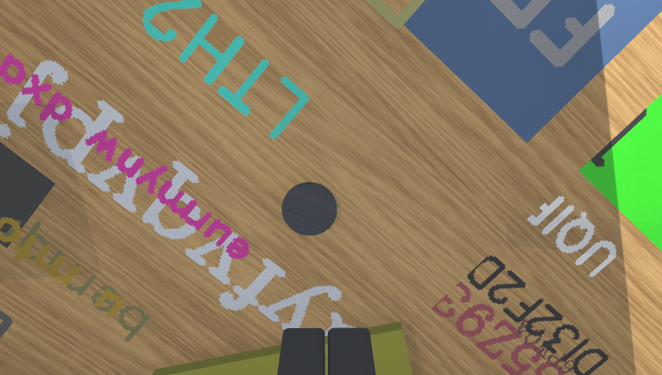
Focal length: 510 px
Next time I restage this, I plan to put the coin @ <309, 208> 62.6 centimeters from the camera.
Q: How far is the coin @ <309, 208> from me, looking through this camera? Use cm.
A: 19.2
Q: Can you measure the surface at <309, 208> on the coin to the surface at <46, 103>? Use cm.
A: 10.2
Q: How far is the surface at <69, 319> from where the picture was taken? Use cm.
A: 21
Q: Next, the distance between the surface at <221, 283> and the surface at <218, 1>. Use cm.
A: 10.6
